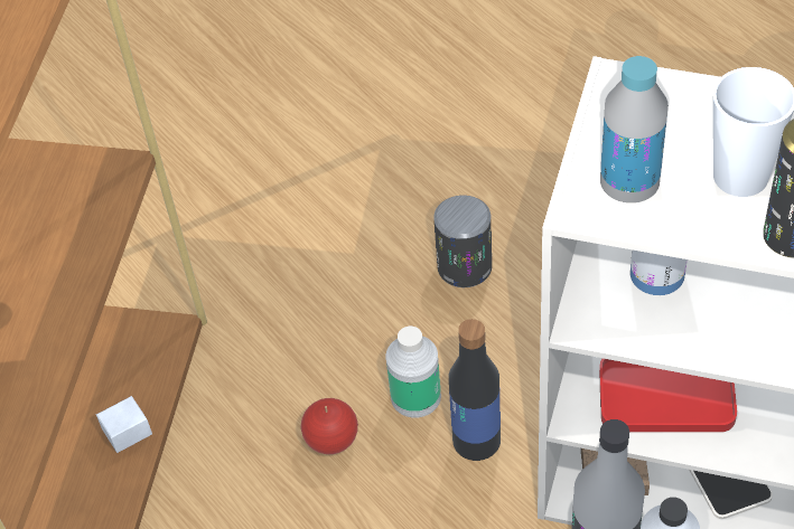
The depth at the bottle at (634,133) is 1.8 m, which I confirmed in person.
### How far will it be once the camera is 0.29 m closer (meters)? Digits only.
1.51

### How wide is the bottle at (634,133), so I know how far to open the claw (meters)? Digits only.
0.07

